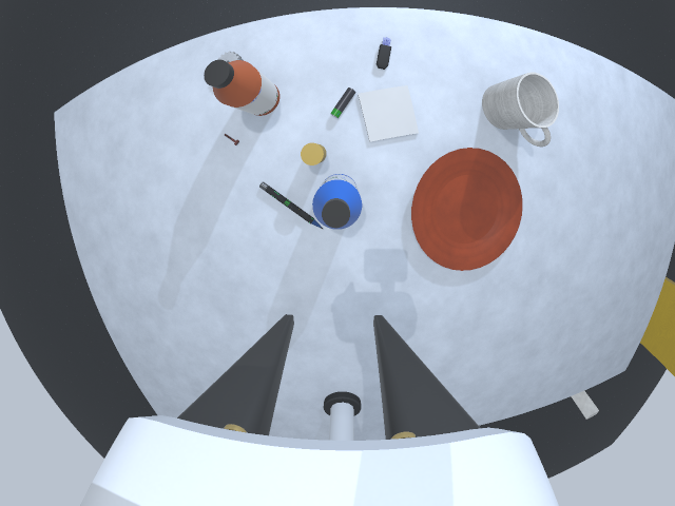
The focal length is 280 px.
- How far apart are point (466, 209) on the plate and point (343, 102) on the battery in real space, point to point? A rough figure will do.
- roughly 26 centimeters
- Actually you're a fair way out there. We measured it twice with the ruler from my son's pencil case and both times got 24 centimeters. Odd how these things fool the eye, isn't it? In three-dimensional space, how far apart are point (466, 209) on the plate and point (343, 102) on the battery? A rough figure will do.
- Straight line: 24 centimeters.
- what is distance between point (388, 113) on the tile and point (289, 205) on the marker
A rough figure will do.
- I get 19 centimeters.
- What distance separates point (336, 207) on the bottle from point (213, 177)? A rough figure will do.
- It comes to 24 centimeters.
